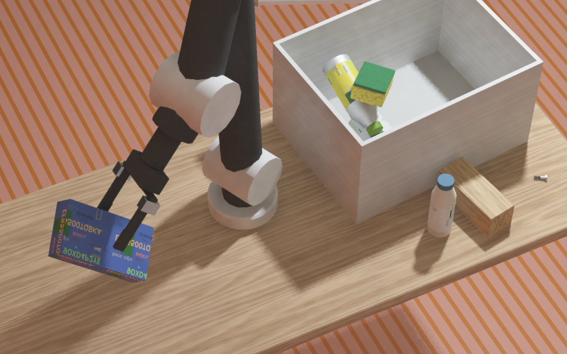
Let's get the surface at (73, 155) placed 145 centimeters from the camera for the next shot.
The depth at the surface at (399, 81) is 309 centimeters.
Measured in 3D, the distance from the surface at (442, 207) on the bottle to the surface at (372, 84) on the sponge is 26 centimeters.
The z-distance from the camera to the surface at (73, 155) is 411 centimeters.
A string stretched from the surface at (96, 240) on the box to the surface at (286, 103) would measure 57 centimeters.
